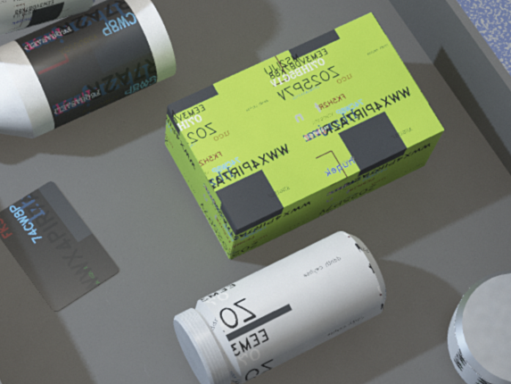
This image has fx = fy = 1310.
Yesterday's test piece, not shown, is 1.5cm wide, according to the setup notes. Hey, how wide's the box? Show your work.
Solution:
Depth ≈ 89.7 cm
Opposite edges: (267, 60), (338, 206)
Apparent size = √((338 - 267)² + (206 - 60)²) = 162 px
Real size = depth × apparent size / focal length = 89.7 × 162 / 1310 = 11.1 cm
